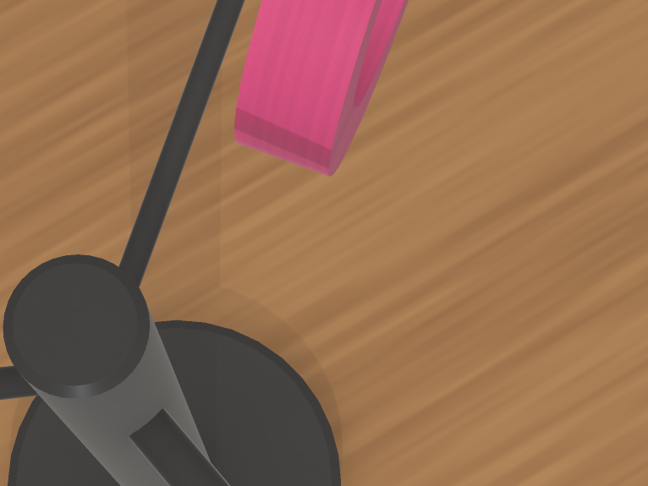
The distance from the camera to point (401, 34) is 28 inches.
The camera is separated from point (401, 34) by 28 inches.
